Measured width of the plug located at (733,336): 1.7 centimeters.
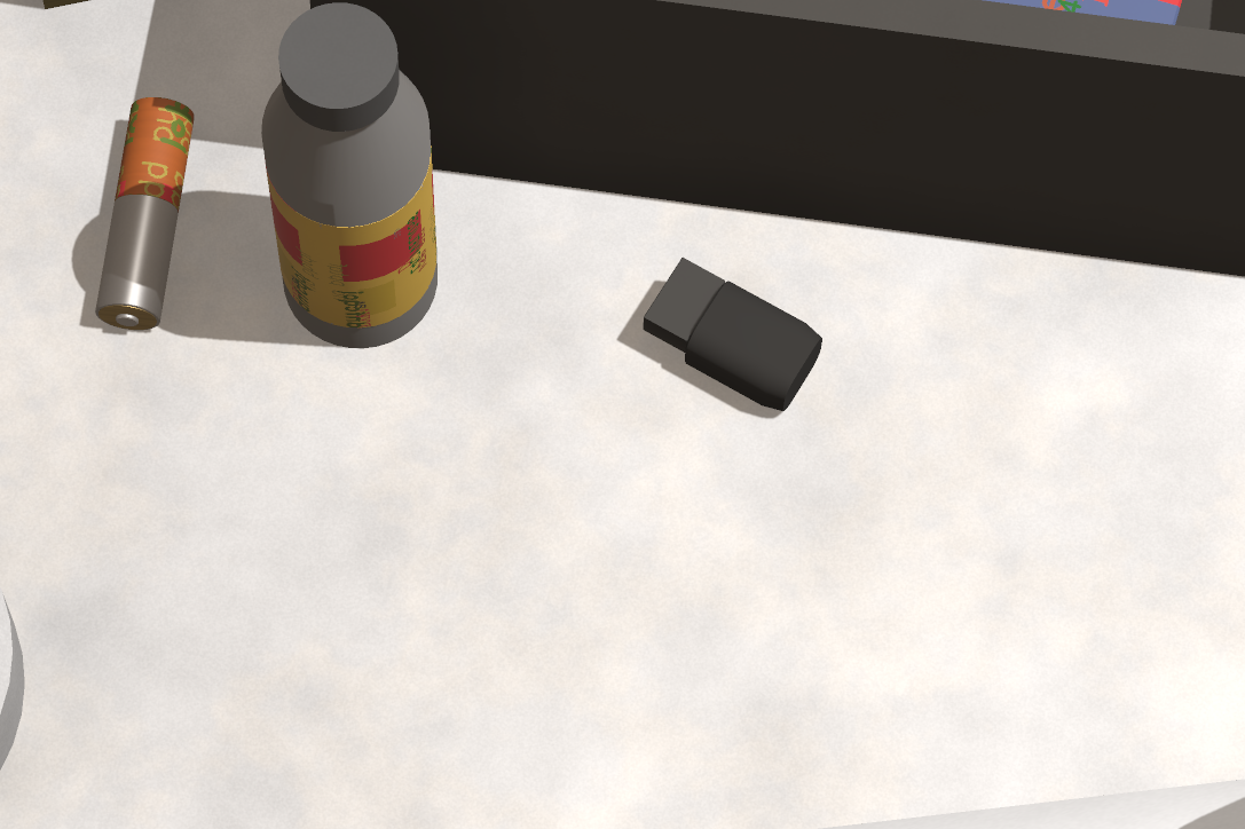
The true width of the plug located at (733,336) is 1.7 centimeters.
